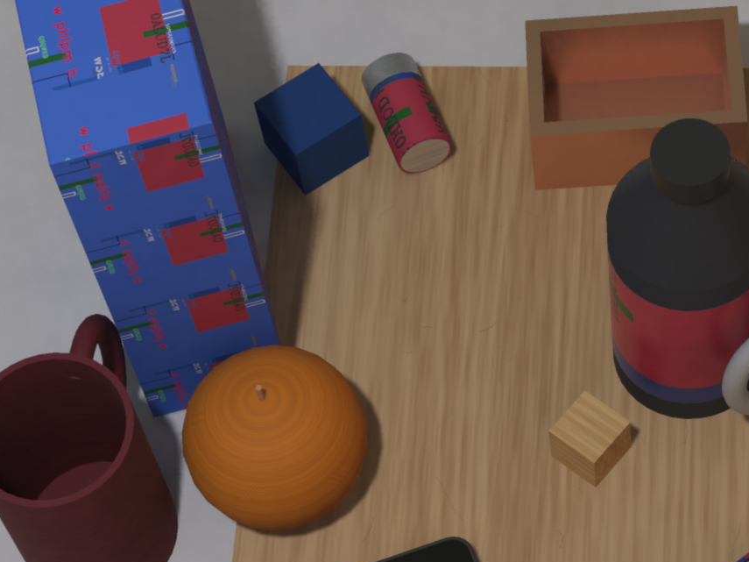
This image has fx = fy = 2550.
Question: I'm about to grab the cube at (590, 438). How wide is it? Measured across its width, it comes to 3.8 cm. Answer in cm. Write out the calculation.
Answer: Physical span = 3.8 cm (given)
So the width is 3.8 cm.
